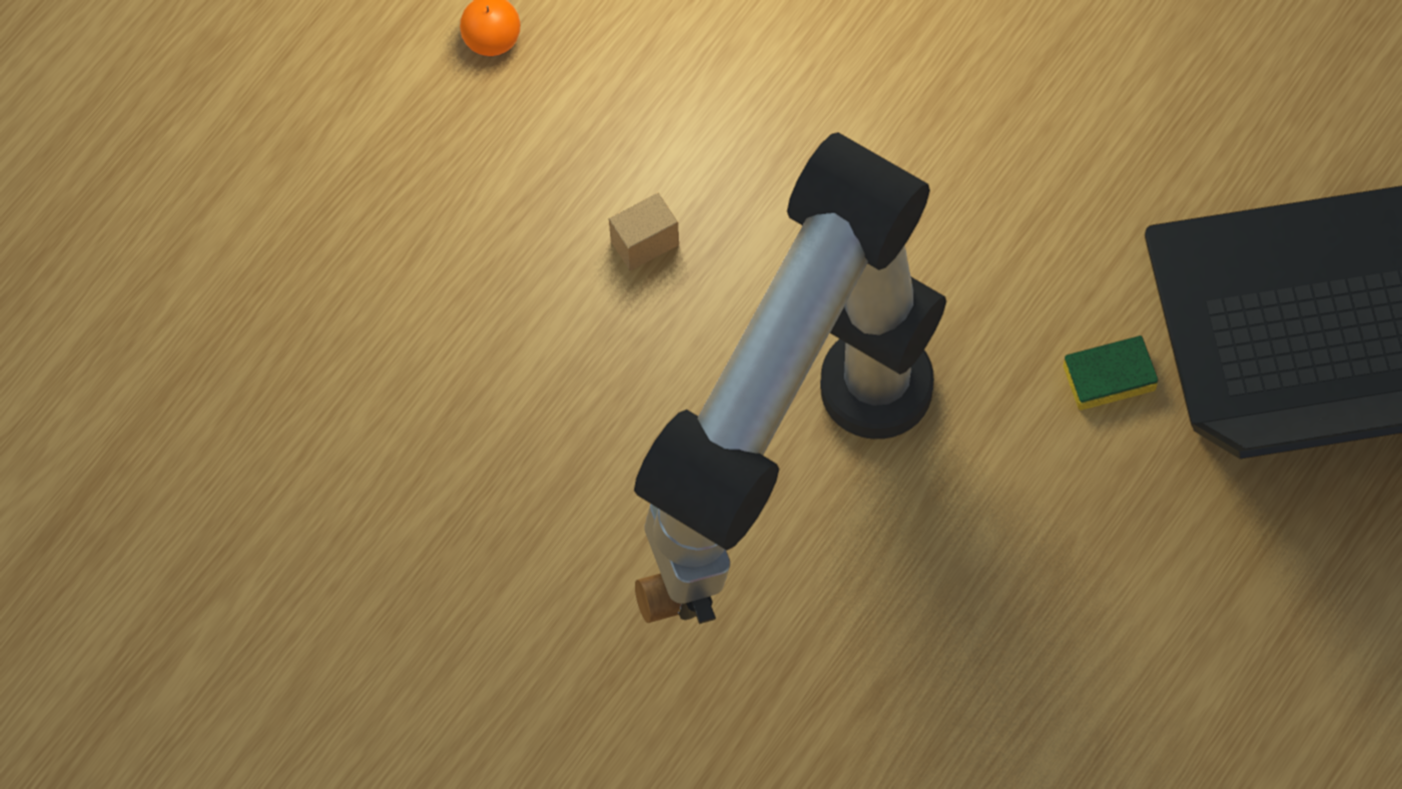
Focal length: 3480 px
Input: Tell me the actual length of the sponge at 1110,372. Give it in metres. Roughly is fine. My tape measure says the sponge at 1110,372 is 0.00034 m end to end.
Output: Roughly 0.1 m. The 0.00034 m figure must have the wrong number or unit.
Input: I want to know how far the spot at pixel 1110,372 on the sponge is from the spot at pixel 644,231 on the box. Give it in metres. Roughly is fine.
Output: My estimate is 0.5 m.
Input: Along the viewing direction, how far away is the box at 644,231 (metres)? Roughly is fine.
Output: The depth is 3.7 m.
